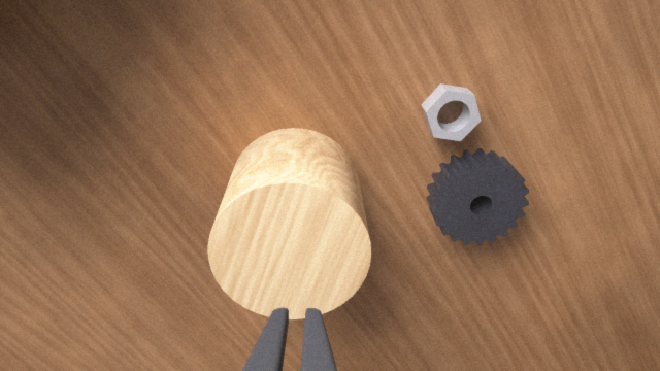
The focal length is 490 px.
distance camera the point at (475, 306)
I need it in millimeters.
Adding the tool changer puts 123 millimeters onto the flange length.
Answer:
246 millimeters.
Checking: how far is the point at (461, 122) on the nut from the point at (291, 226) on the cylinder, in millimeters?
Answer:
84 millimeters.
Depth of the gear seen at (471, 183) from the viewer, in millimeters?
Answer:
200 millimeters.
